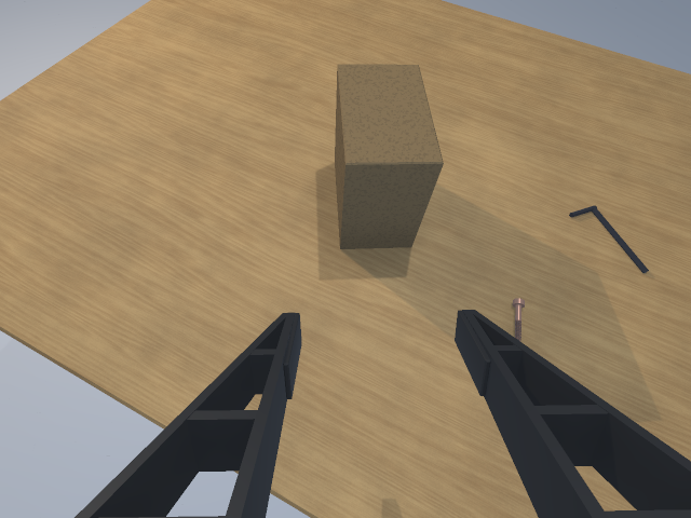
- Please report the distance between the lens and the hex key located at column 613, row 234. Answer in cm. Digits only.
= 29.2
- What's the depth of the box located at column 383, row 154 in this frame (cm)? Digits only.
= 20.5
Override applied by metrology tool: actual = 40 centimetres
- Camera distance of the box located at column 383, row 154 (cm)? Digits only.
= 40
